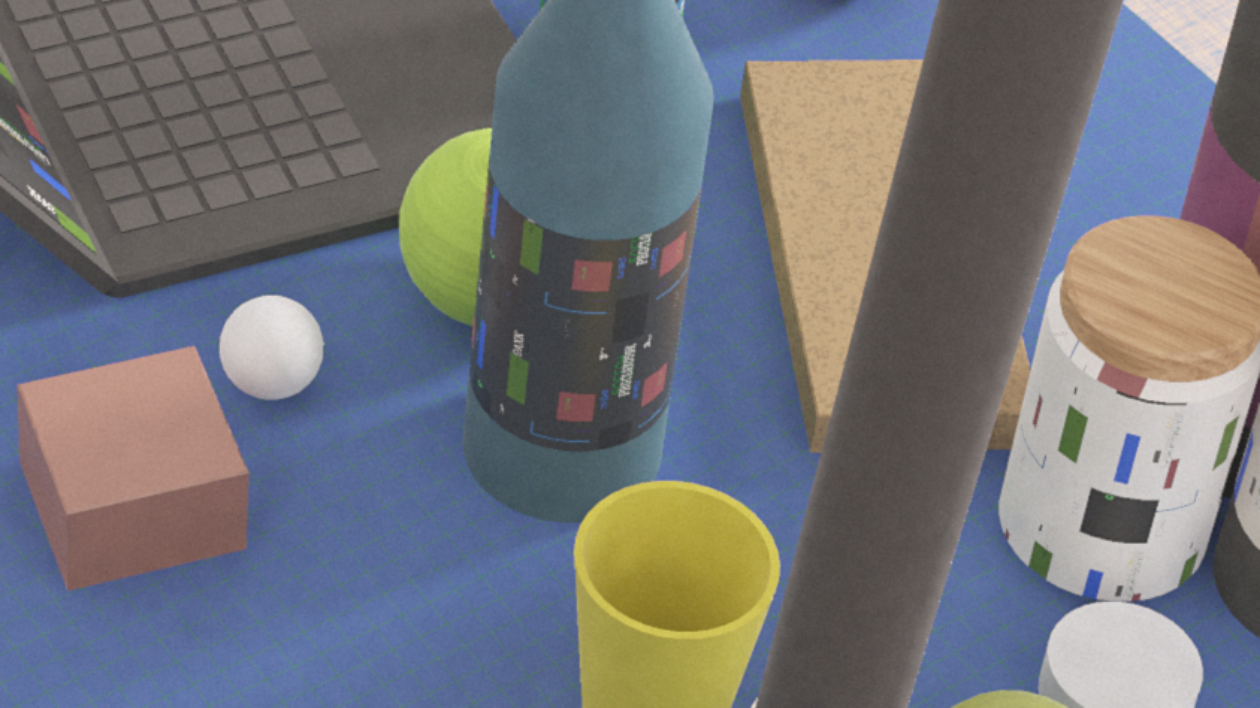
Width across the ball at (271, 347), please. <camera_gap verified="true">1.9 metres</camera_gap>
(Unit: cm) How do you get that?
Depth: about 190.0 cm (as stated)
Edges: (220, 348), (322, 348)
Size in the image = 322 - 220 = 102 px
Focal length: about 3780 px
Actual size = depth * size in the image / focal length = 190.0 * 102 / 3780 = 5.1 cm
